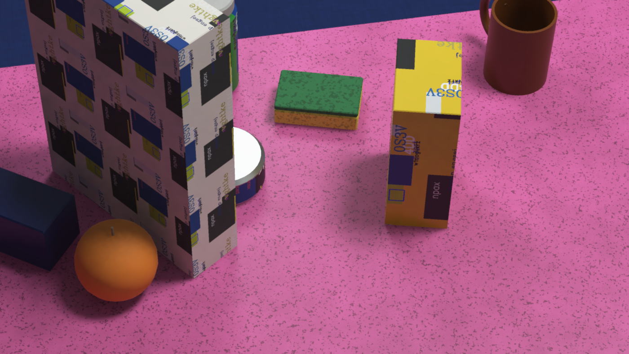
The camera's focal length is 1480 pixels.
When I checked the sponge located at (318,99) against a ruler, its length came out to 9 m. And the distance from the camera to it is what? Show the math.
9 m can't be right, so I'll go by the picture.
True size ≈ 8.8 cm
Endpoints: (276, 95), (360, 103)
Size in pixels = √((360 − 276)² + (103 − 95)²) = 84 px
Distance from the camera = focal length × true size ÷ size in pixels = 1480 × 8.8 ÷ 84 = 155.0 cm
